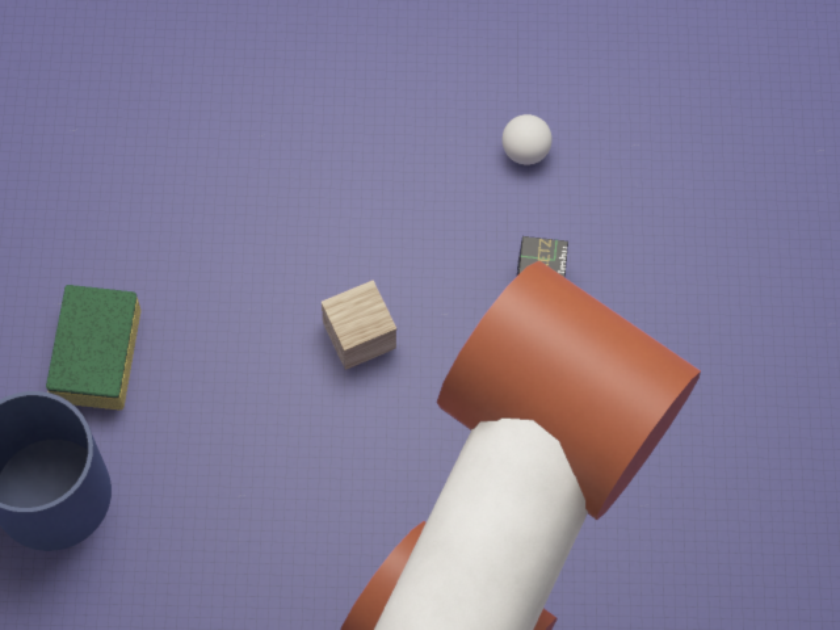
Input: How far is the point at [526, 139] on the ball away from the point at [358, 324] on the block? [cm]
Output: Roughly 21 cm.
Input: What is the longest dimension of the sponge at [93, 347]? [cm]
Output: Around 9 cm, longest side.
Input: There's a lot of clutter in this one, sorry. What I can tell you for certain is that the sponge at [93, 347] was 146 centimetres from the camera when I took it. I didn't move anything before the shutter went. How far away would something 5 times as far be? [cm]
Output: Going by the figure you gave, it's 730 cm.
